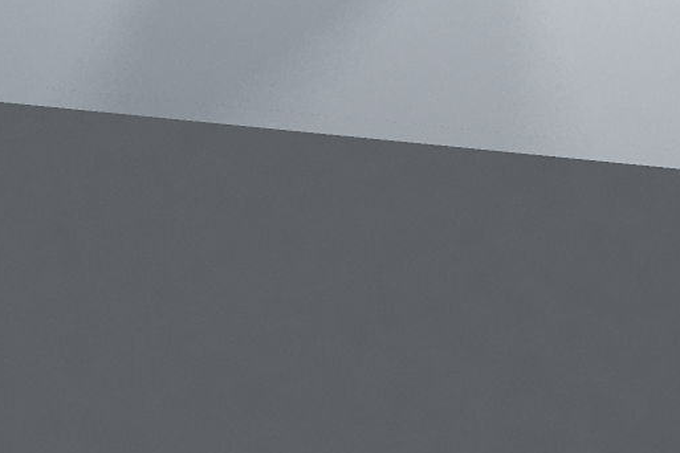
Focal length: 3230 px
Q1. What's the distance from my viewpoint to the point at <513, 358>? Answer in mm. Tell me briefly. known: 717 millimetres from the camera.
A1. In camera coordinates, the point at <513, 358> has a depth of 717 millimetres.

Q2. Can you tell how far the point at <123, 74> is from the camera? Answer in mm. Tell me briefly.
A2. The distance between the lens and the point at <123, 74> is 738 millimetres.

